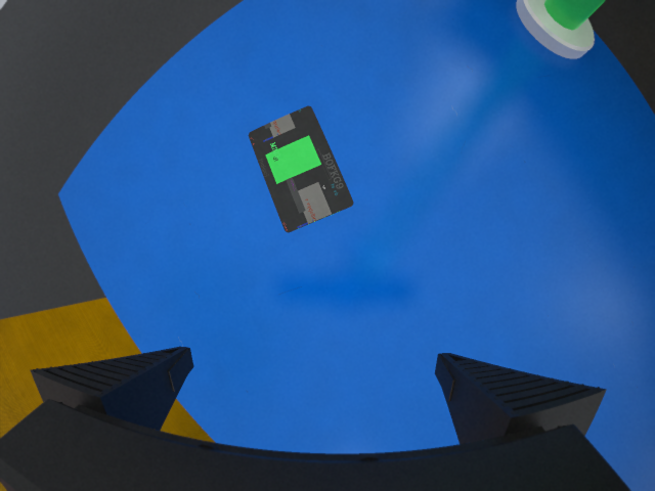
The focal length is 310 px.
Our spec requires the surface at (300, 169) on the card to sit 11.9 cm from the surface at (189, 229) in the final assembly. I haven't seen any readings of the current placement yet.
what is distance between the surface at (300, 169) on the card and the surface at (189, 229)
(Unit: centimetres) 10.1
